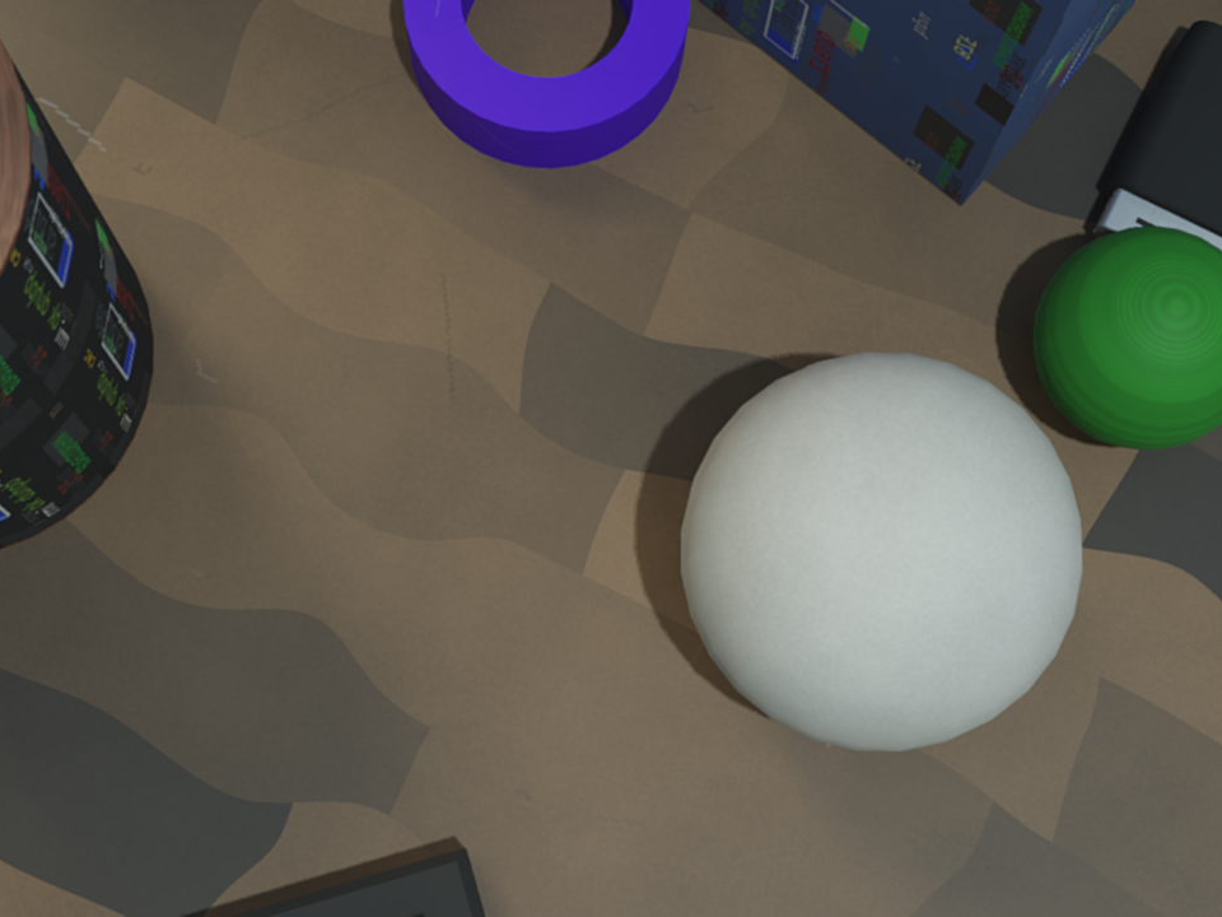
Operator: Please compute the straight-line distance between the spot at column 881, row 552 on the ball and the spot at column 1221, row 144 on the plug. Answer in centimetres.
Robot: 12.7 centimetres.
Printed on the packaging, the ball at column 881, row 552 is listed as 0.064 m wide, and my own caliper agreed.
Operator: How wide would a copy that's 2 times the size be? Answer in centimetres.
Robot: 12.8 centimetres.
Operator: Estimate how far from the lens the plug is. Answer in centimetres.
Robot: 41.8 centimetres.
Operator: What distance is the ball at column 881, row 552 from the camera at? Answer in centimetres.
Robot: 34.4 centimetres.
